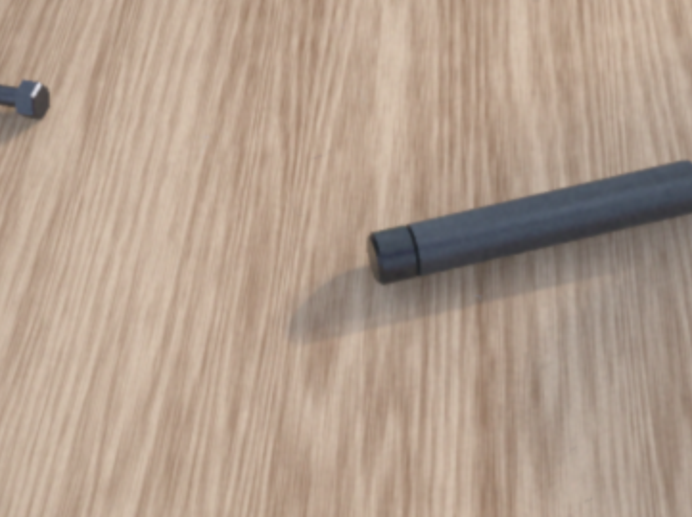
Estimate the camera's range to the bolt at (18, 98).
About 0.224 m.
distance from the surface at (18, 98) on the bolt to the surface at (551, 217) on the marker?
Roughly 0.143 m.
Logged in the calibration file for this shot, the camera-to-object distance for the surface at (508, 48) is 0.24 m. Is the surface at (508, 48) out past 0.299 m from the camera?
No
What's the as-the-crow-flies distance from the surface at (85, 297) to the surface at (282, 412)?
0.058 m
